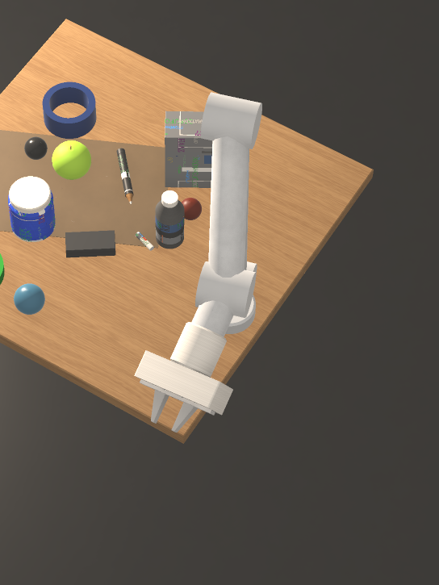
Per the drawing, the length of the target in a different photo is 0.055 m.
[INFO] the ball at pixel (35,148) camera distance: 3.56 m.
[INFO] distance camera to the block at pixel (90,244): 3.46 m.
